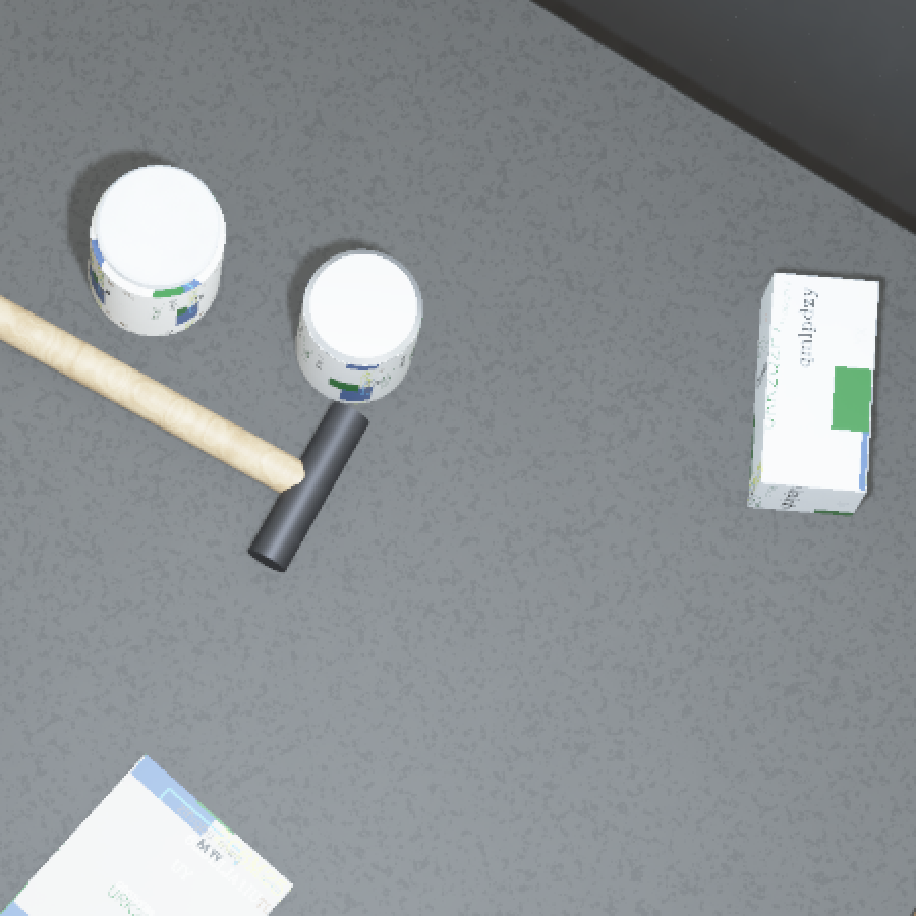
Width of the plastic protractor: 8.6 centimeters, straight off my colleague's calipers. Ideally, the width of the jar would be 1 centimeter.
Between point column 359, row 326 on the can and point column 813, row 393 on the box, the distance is 29 centimeters.
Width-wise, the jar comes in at 8 centimeters.
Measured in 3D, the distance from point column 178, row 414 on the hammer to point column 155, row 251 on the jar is 13 centimeters.
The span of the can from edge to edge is 7 centimeters.
